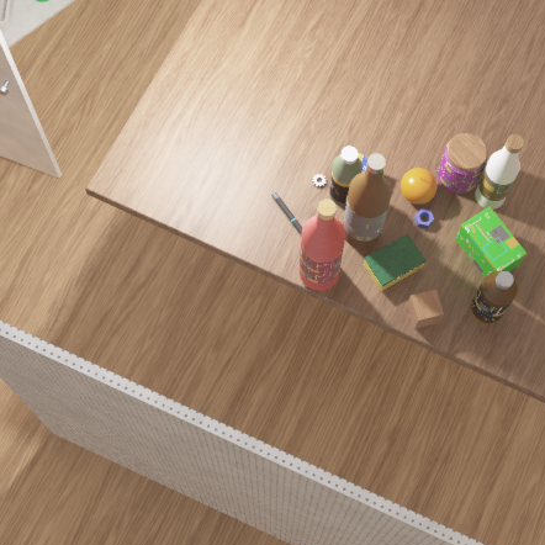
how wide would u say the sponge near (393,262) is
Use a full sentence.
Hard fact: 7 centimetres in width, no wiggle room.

Width-wise, the sponge near (393,262) comes in at 7 centimetres.

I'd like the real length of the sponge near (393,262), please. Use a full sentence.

The overall length of the sponge near (393,262) works out to 11 centimetres.

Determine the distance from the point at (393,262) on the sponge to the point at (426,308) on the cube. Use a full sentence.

The straight-line distance between the point at (393,262) on the sponge and the point at (426,308) on the cube is 12 centimetres.

